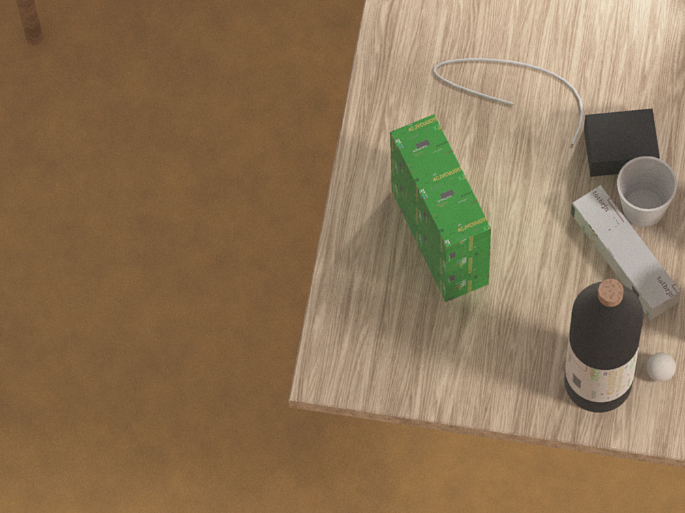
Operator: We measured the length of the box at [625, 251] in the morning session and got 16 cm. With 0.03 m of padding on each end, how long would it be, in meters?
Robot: 0.22
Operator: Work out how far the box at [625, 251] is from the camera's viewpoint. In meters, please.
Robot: 3.58
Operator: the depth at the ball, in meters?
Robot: 3.53
